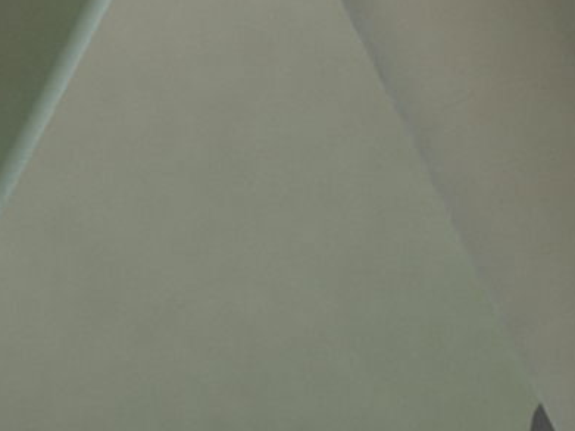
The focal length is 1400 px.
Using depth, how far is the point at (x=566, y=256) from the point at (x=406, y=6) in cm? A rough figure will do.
6
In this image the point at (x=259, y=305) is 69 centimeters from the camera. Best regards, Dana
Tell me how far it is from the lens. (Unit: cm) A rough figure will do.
69
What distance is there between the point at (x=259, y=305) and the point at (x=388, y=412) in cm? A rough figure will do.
8
